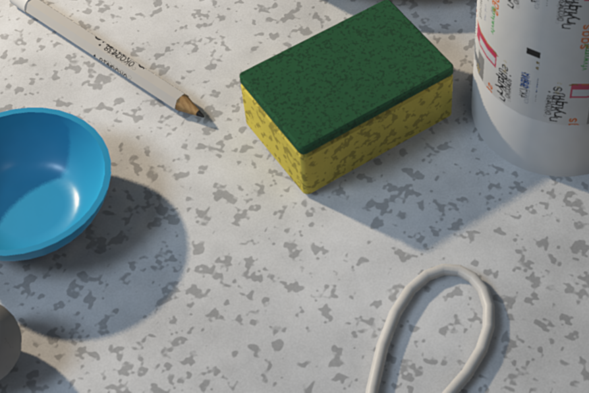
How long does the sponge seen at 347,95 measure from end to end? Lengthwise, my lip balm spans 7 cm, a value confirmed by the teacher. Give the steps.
Depth ≈ 64.7 cm
Edge pixels: (261, 141), (433, 45)
Span in the image = √((433 - 261)² + (141 - 45)²) = 197 px
Focal length ≈ 1320 px
Physical span = depth · span in the image / focal length = 64.7 · 197 / 1320 = 9.7 cm
